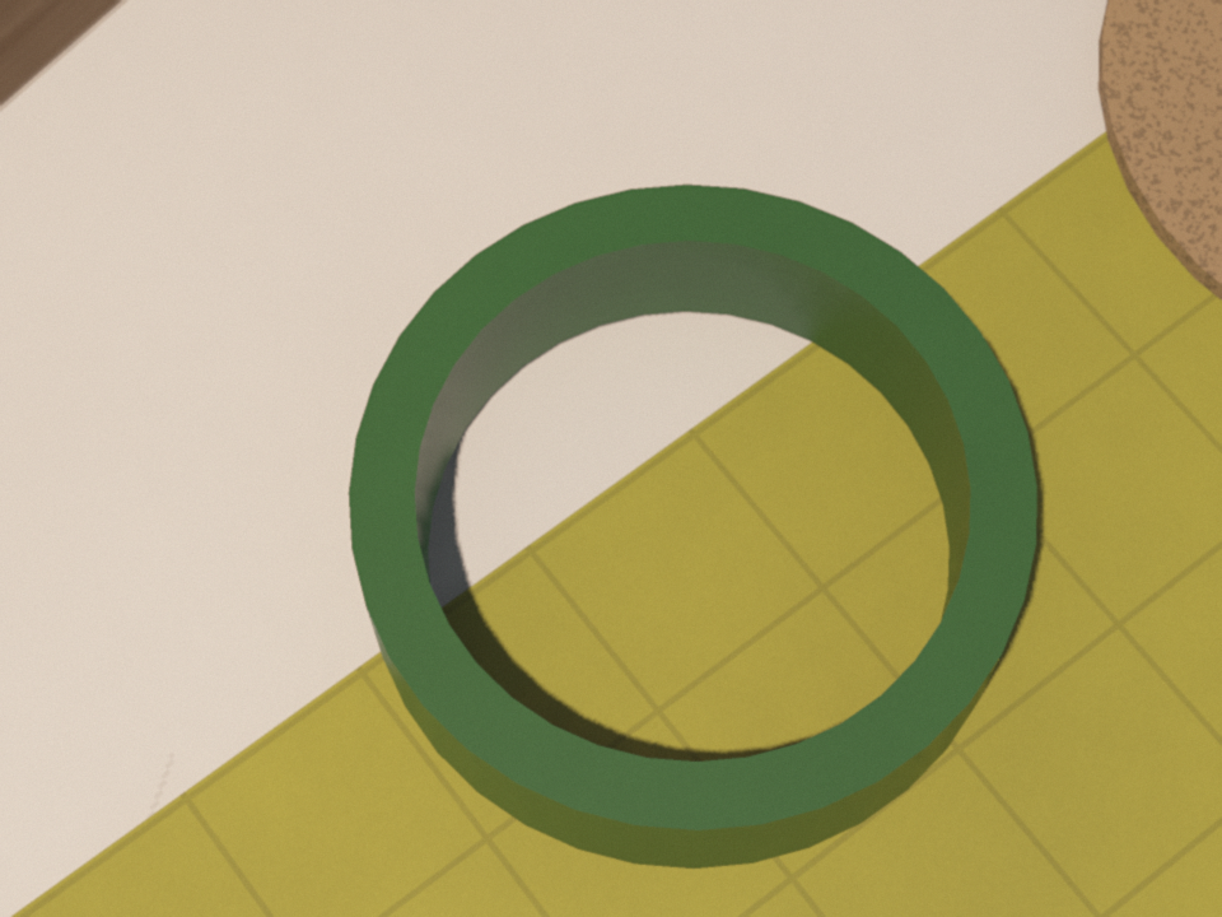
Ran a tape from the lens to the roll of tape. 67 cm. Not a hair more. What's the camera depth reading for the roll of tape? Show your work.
Depth ≈ 67.0 cm (as stated)
Answer: 67.0 cm
